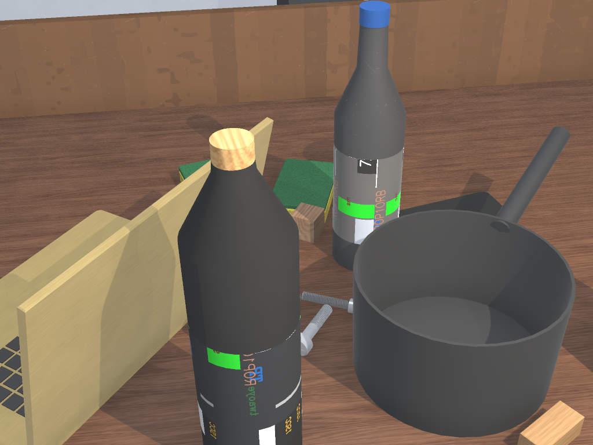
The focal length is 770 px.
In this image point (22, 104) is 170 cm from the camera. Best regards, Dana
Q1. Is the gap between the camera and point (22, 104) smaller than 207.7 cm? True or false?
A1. true

